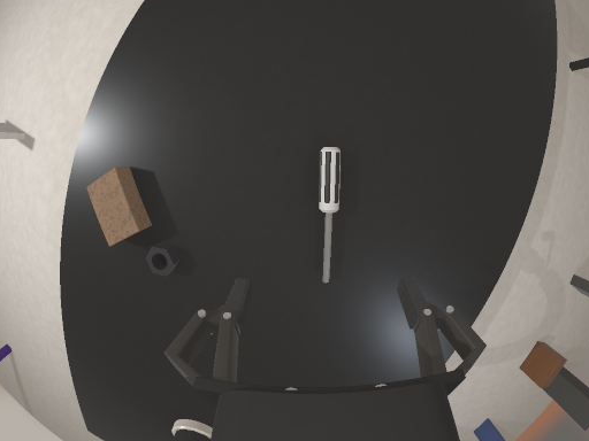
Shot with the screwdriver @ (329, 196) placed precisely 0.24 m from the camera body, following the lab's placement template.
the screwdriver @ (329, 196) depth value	0.24 m.
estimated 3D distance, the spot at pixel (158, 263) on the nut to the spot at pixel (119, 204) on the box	0.08 m.
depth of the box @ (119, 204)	0.227 m.
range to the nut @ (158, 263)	0.264 m.
